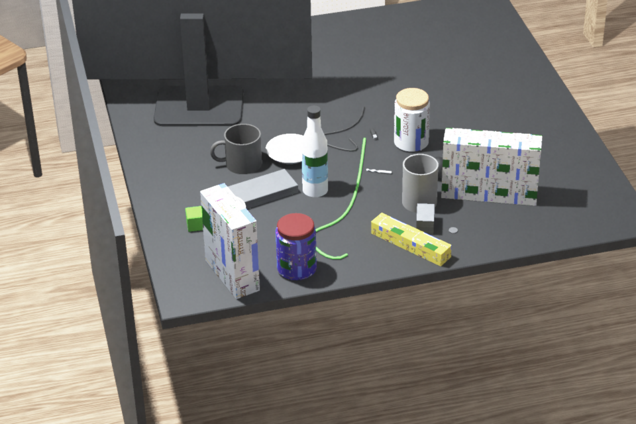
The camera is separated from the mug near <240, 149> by 3.85 m.
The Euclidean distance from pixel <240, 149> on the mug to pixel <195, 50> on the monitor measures 0.3 m.
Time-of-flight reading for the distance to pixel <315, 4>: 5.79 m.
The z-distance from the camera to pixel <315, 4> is 5.79 m.
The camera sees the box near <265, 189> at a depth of 3.8 m.
